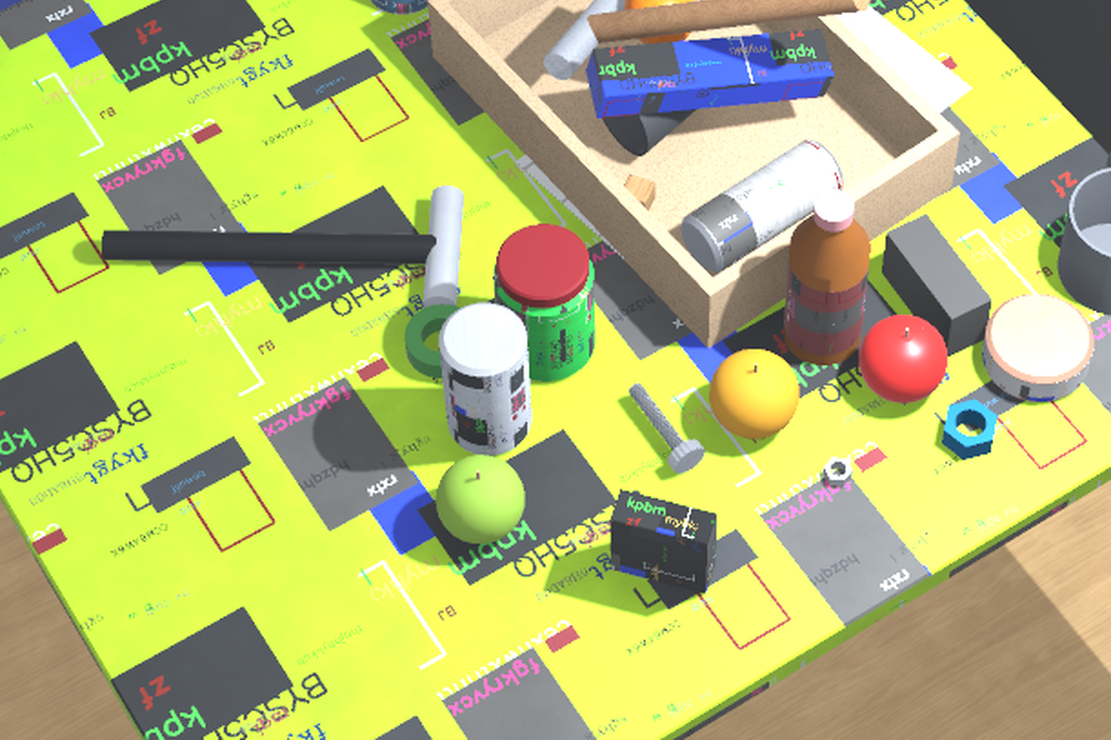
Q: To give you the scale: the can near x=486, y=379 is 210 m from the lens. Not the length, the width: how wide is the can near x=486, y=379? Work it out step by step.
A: 210 m can't be right, so I'll go by the picture.
Depth ≈ 206.8 cm
Endpoints: (445, 383), (528, 374)
Span in pixels = √((528 - 445)² + (383 - 374)²) = 83 px
Focal length ≈ 2760 px
Actual span = depth × span in pixels / focal length = 206.8 × 83 / 2760 = 6.2 cm
